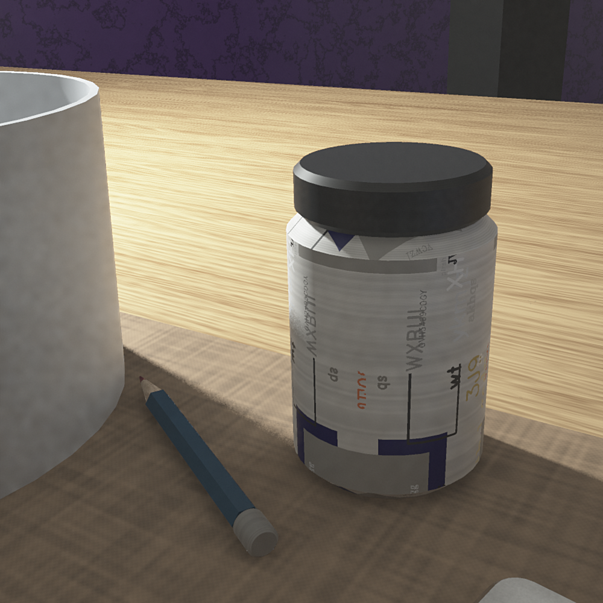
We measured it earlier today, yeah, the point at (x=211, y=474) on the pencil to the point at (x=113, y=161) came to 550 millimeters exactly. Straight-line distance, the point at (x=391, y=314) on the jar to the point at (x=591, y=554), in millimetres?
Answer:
I get 93 millimeters.
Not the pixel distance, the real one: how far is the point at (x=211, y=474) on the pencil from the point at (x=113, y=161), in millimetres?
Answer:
I get 550 millimeters.
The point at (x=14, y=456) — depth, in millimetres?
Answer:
It's 272 millimeters away.
